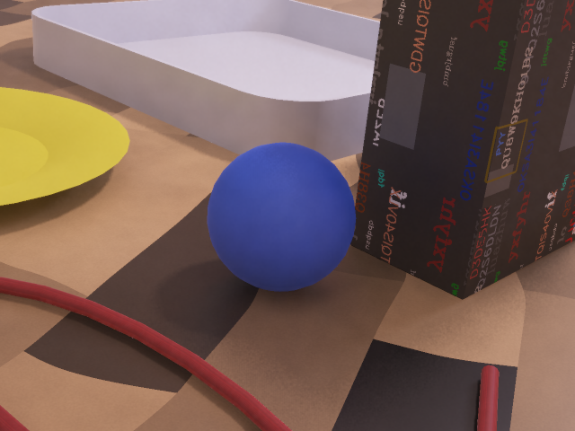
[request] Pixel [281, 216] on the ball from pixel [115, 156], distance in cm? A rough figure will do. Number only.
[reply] 14
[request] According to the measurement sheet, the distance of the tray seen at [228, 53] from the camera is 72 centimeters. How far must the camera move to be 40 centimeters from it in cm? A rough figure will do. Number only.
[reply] 32
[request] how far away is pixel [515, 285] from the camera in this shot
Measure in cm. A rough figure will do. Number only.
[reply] 36
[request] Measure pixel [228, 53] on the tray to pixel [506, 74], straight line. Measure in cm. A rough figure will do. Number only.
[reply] 45
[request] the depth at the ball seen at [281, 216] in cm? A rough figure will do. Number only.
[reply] 30
